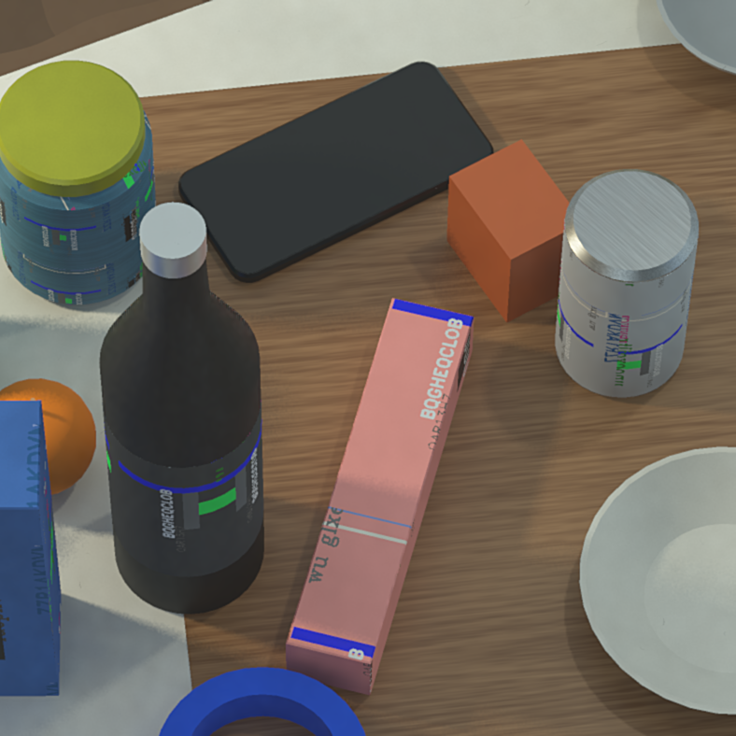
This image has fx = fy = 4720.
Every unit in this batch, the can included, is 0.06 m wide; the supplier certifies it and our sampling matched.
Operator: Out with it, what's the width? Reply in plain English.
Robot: 0.06 m wide.
